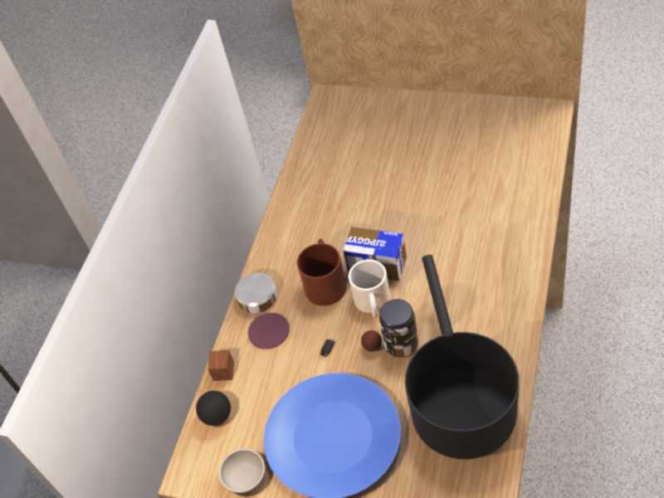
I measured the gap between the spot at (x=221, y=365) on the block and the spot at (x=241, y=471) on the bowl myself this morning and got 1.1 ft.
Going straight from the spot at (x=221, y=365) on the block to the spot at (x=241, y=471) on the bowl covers 1.1 ft.
